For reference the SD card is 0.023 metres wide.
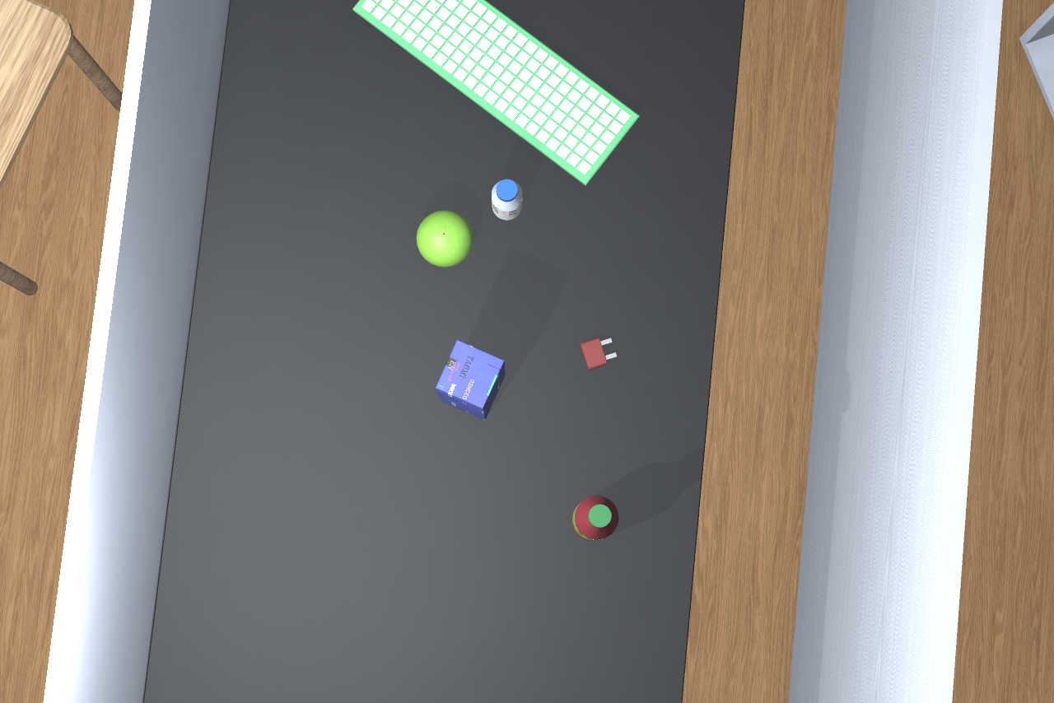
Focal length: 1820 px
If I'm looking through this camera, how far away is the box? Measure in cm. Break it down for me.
True size: about 7.8 cm
Edges: (444, 368), (497, 391)
Size in pixels = sqrt((497 - 444)^2 + (391 - 368)^2) = 58 px
Distance from the camera = focal length * true size / size in pixels = 1820 * 7.8 / 58 = 244.8 cm
